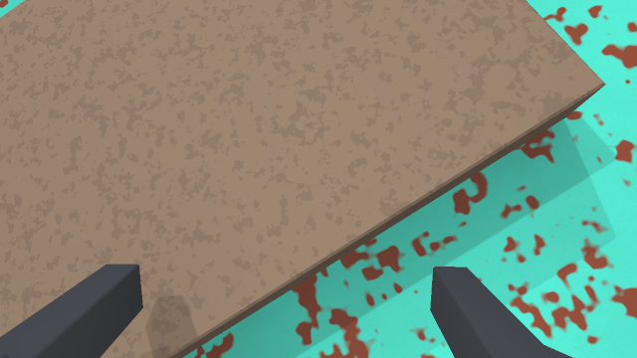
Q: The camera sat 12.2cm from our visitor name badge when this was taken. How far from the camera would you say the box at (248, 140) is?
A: About 12.4cm.
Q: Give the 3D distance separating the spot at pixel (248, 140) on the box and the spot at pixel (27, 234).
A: roughly 8.5cm
